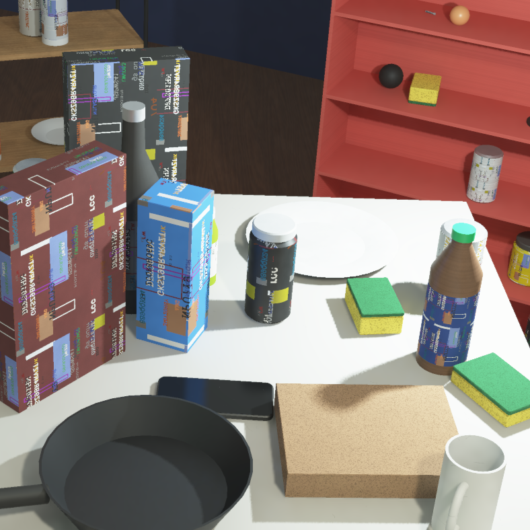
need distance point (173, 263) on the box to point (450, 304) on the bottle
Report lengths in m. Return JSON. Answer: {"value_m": 0.36}
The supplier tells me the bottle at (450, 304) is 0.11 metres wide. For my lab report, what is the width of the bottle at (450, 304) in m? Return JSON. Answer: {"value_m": 0.11}
